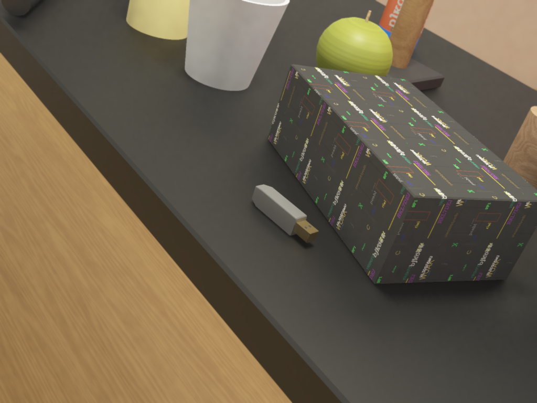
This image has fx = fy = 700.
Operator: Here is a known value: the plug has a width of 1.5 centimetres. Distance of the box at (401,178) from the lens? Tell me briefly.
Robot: 37.5 centimetres.
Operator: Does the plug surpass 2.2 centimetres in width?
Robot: No
